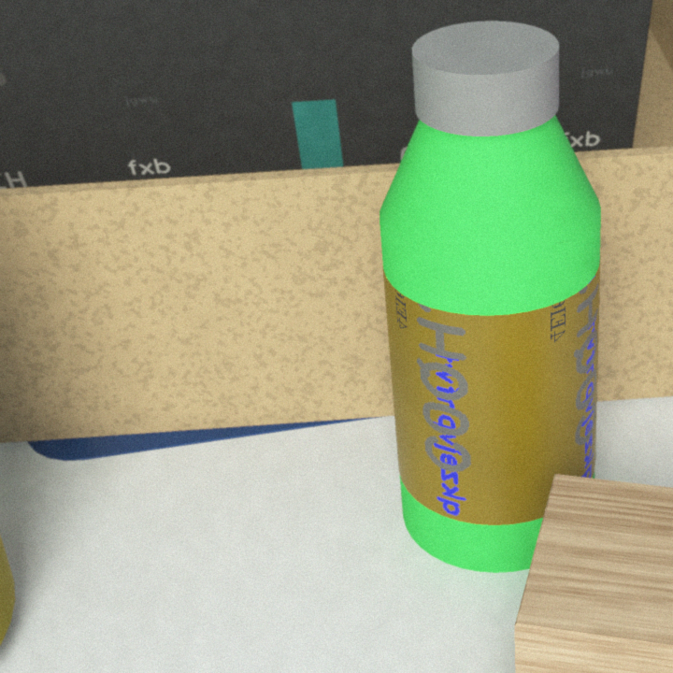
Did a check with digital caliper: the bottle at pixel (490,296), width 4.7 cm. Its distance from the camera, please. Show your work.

True size = 4.7 cm (from the question)
Edges: (385, 297), (598, 297)
Apparent size = 598 - 385 = 213 px
Focal length ≈ 1330 px
Distance = focal length · true size / apparent size = 1330 · 4.7 / 213 = 29.3 cm
